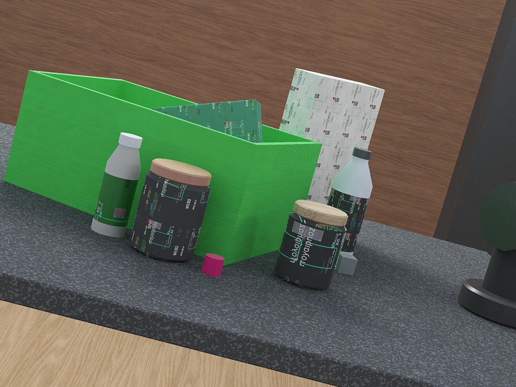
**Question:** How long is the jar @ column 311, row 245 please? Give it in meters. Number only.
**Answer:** 0.12

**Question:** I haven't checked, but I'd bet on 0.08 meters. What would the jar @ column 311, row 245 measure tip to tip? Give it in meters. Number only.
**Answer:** 0.12

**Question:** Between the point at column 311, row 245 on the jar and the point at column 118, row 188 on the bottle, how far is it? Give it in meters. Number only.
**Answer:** 0.27

